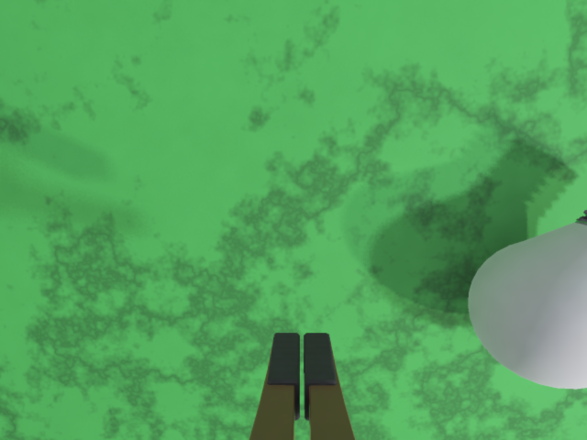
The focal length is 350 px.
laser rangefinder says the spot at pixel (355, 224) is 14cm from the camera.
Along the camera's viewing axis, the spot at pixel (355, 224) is 14cm out.
